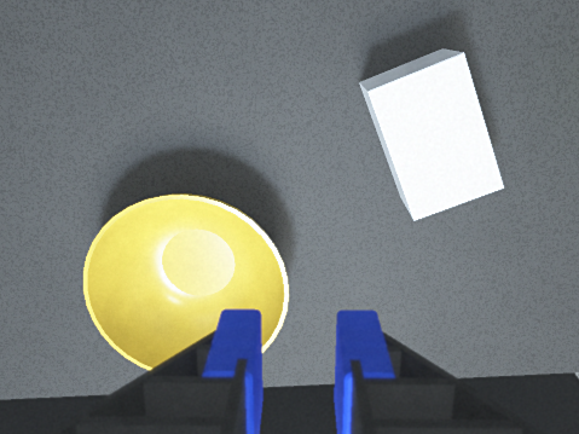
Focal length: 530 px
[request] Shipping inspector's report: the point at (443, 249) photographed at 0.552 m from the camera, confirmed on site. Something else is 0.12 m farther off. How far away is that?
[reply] 0.672 m.
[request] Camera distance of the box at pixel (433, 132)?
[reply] 0.44 m.
